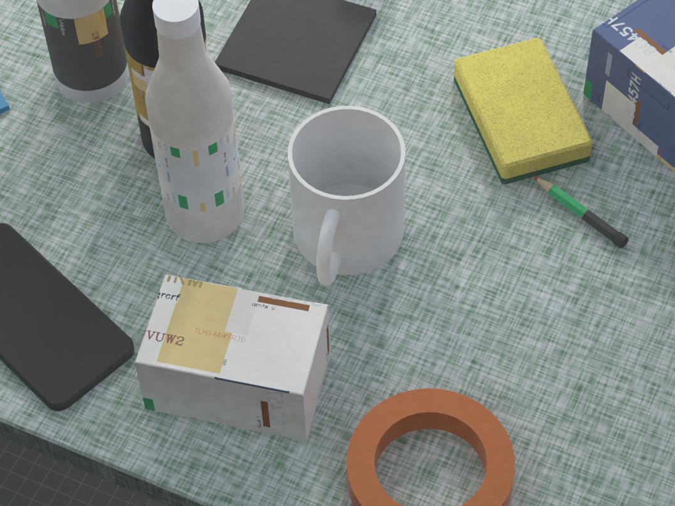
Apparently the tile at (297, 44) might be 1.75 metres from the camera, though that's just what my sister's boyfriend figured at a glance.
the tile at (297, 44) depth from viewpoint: 1.43 metres
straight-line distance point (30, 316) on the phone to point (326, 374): 0.22 metres
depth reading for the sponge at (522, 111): 1.37 metres
